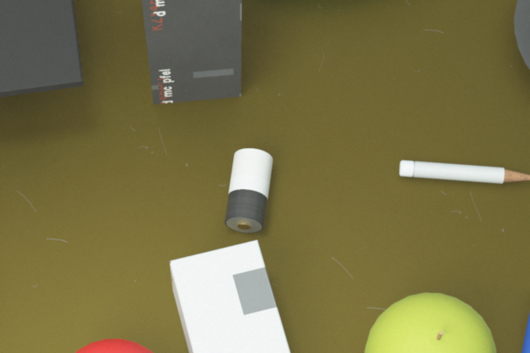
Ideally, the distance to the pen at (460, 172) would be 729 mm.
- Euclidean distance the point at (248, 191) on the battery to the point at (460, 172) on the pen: 143 mm
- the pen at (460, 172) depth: 903 mm
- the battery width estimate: 25 mm
